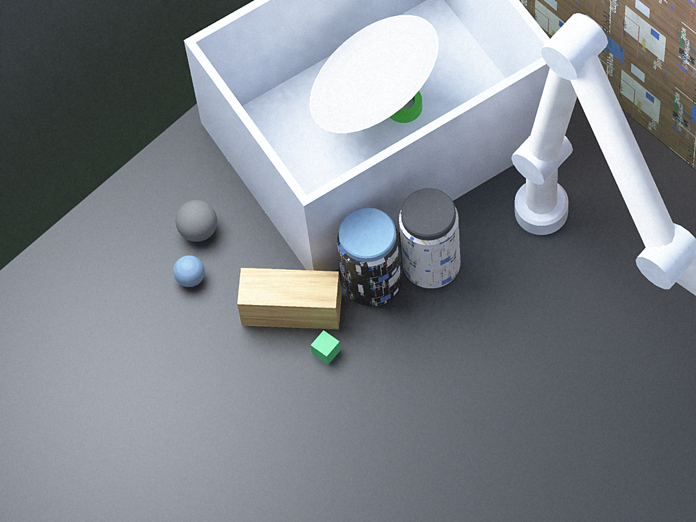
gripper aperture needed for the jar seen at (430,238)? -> It's about 0.08 m across.
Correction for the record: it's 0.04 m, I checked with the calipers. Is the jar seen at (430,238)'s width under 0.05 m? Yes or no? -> Yes
